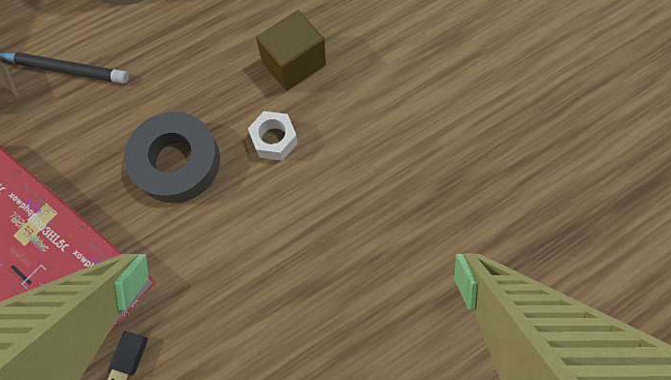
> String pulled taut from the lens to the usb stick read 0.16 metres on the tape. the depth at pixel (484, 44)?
It's 0.45 metres away.
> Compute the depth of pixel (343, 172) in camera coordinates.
Roughly 0.415 metres.
